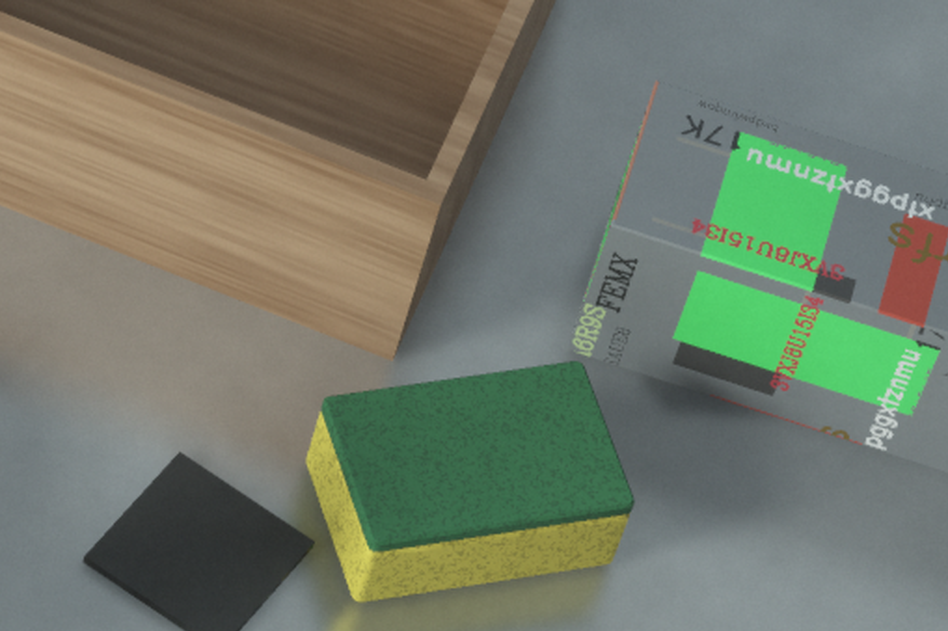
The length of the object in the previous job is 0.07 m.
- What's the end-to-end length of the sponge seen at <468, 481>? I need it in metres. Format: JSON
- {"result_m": 0.1}
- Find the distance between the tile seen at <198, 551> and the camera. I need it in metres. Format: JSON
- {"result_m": 1.89}
